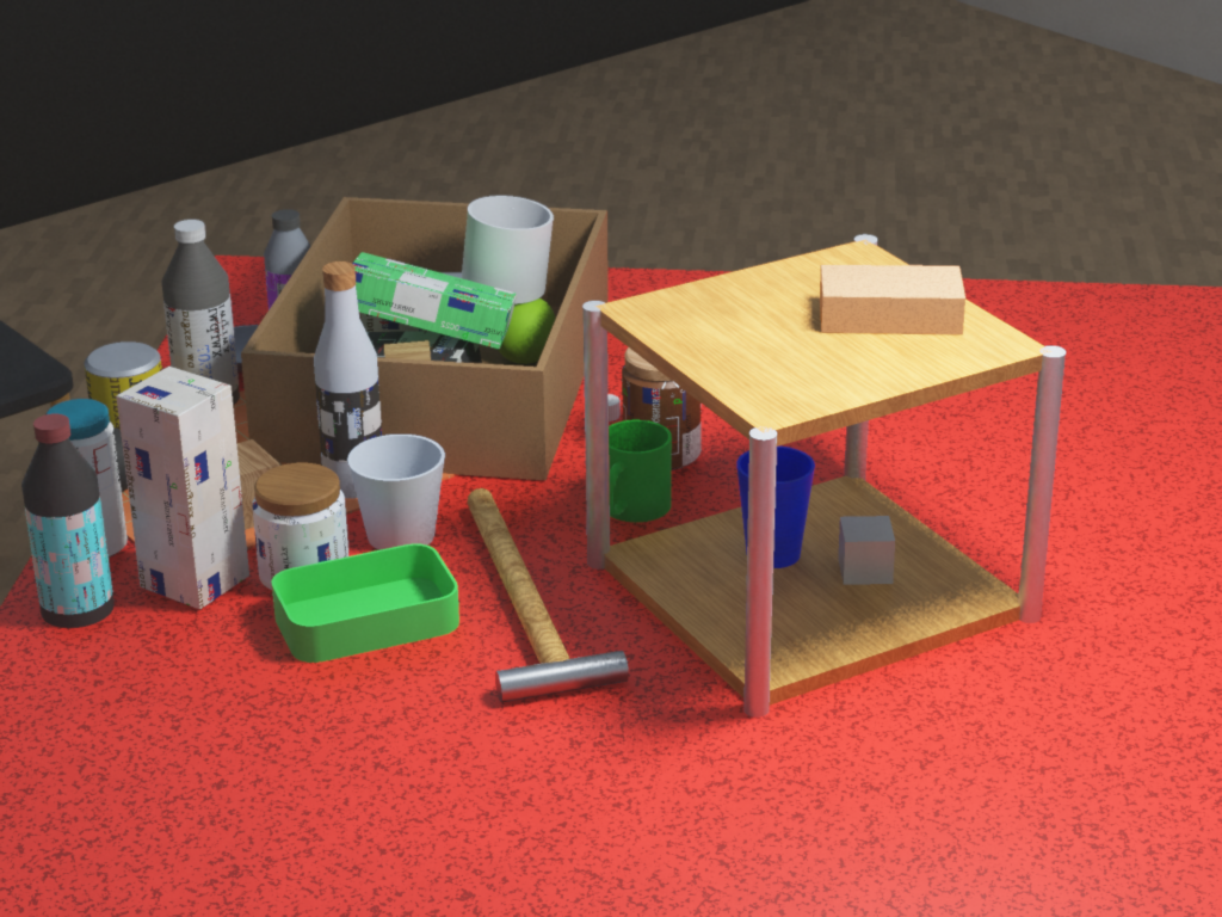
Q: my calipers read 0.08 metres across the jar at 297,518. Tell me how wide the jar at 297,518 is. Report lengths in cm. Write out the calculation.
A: Physical span = 8.0 cm (your figure)
No estimate is needed, so the answer is 8.0 cm.
